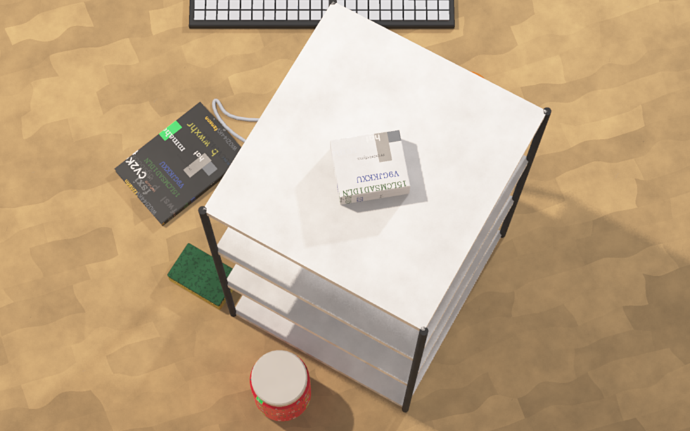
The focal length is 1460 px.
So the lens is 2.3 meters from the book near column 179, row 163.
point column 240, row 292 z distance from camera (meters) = 2.06
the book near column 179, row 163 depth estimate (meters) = 2.3
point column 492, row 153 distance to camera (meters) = 1.77
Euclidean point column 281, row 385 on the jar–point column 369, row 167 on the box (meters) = 0.48
